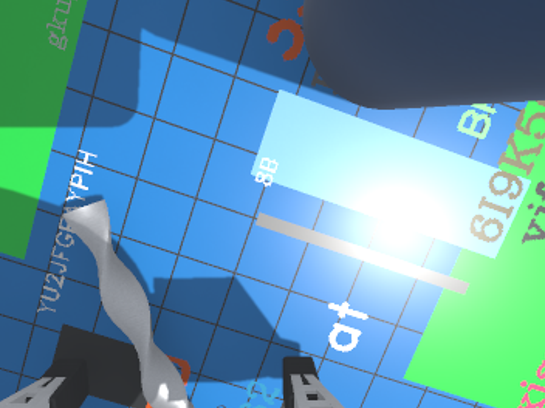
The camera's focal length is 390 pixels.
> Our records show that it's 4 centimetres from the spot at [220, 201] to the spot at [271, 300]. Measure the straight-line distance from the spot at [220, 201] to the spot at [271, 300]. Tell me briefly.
4 centimetres
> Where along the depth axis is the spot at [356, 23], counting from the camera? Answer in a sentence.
It's 7.1 centimetres away.
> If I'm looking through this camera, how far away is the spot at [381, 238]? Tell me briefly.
Depth: 14 centimetres.
